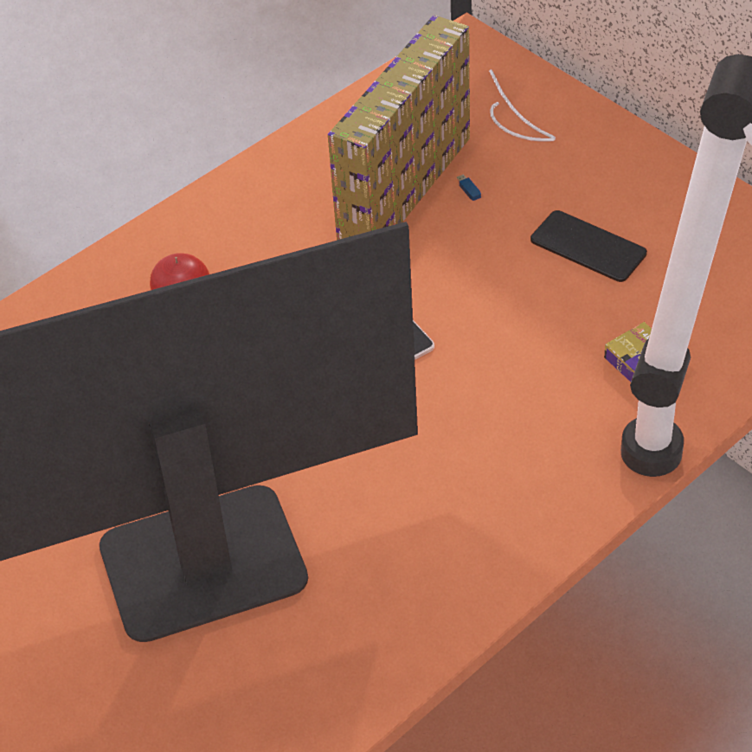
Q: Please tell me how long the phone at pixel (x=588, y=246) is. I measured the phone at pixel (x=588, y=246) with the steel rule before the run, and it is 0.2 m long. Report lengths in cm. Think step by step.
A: True size = 20.0 cm (from the question)
No estimate is needed, so the answer is 20.0 cm.
